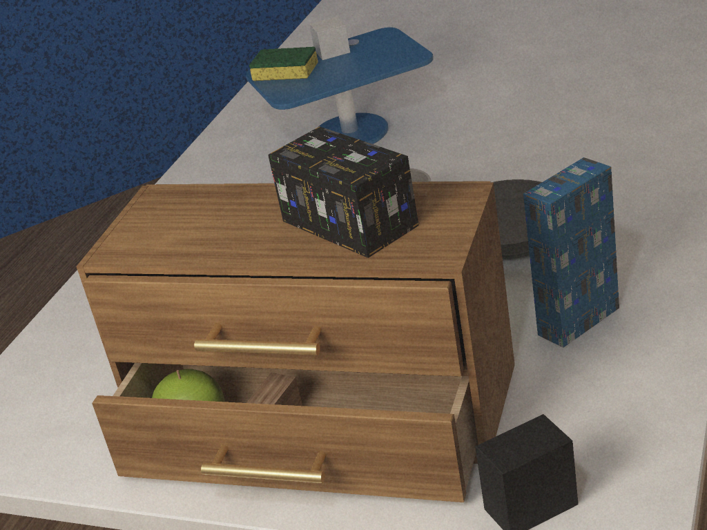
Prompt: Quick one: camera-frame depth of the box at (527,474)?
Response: 104.1 cm

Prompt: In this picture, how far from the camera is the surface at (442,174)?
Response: 166.1 cm

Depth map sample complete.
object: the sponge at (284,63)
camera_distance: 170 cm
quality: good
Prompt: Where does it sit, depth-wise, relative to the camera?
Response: 170 cm

